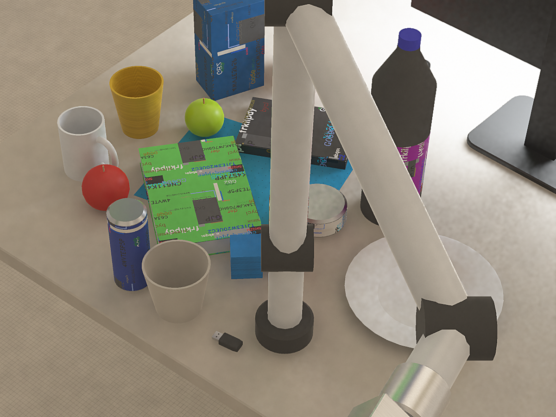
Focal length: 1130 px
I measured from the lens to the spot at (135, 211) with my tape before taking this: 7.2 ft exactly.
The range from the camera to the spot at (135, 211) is 7.2 ft.
